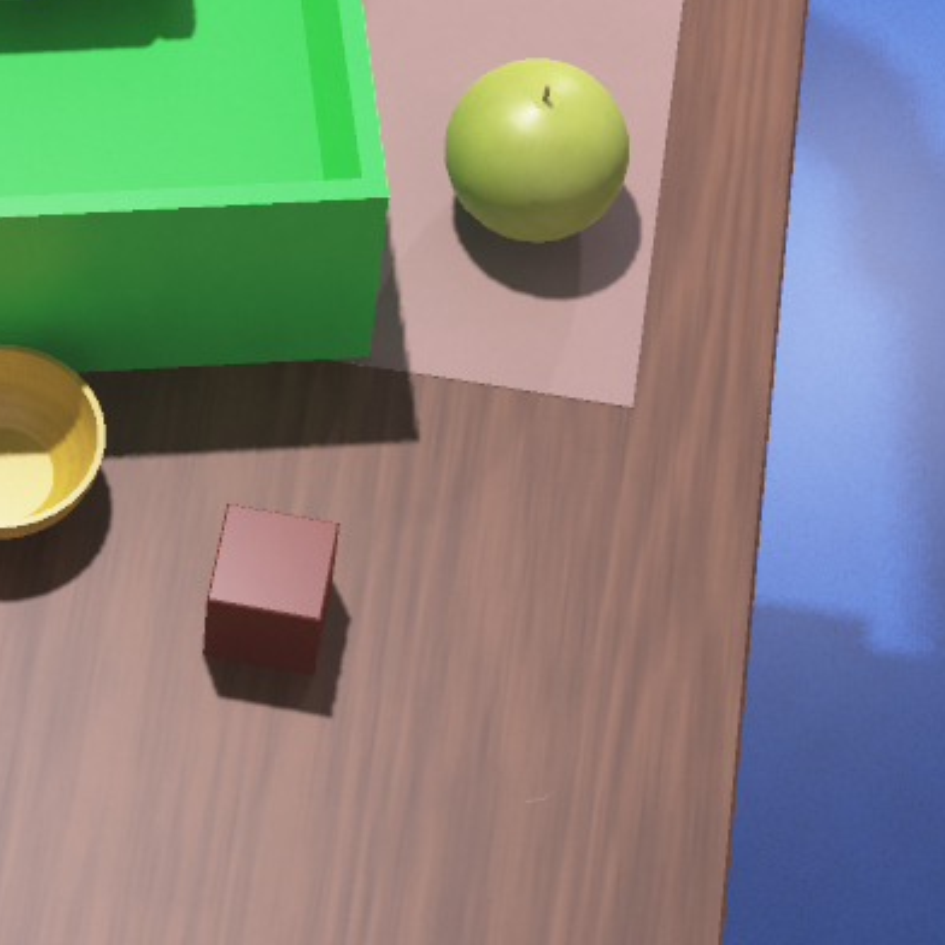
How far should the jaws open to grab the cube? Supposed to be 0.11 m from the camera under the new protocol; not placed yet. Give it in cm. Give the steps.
Depth ~ 167.9 cm
Edge pixels: (213, 578), (327, 599)
Apparent size = sqrt((327 - 213)**2 + (599 - 578)**2) = 116 px
Focal length ~ 4170 px
True size = depth * apparent size / focal length = 167.9 * 116 / 4170 = 4.7 cm
